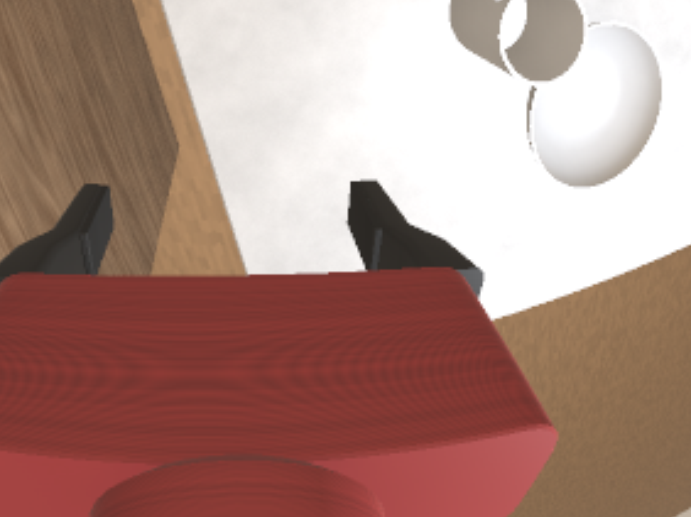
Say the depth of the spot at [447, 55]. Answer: 15.5 inches.
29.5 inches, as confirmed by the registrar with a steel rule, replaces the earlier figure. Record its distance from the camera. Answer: 29.5 inches.
